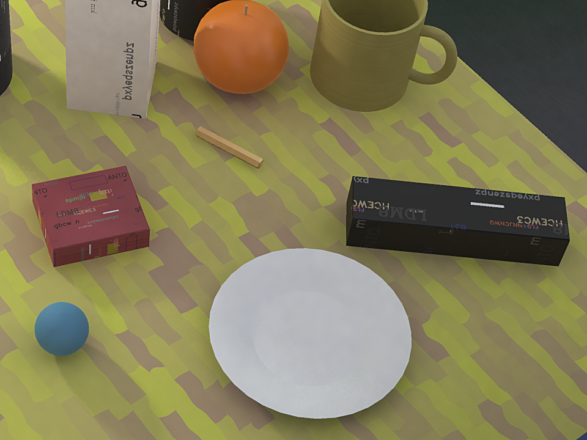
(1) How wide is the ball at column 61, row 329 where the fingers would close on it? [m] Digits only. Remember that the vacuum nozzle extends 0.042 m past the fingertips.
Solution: 0.038
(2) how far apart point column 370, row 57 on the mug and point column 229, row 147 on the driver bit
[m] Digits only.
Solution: 0.142
